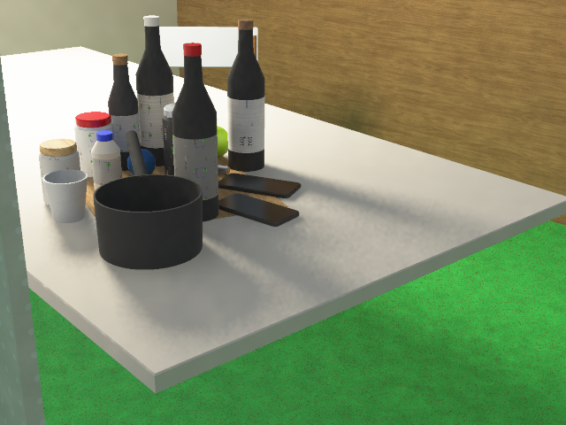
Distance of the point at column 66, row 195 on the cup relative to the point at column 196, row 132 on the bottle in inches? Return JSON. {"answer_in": 9.8}
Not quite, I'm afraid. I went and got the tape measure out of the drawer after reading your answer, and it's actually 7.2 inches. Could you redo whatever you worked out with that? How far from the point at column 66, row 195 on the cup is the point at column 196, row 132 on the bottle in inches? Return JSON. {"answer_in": 7.2}
